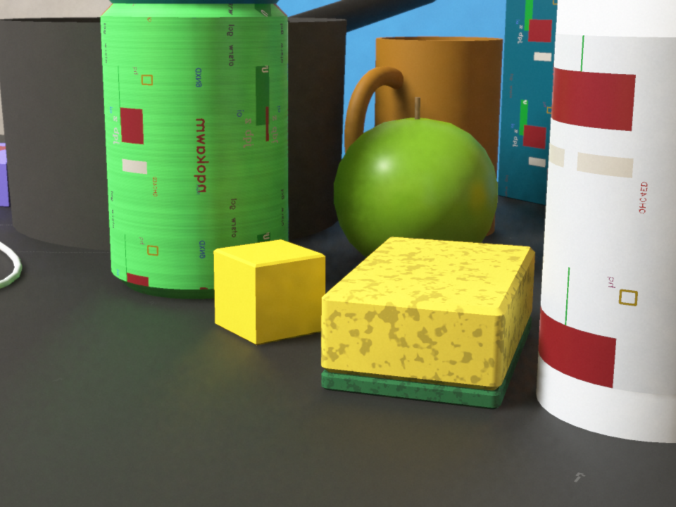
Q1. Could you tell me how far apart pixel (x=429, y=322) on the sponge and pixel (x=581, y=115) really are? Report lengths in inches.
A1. 3.1 inches.

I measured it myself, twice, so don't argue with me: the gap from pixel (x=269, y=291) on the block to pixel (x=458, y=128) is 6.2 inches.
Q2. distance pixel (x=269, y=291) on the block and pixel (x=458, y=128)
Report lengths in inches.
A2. 6.2 inches.

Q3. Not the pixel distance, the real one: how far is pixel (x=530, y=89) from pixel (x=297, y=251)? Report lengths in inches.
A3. 12.9 inches.

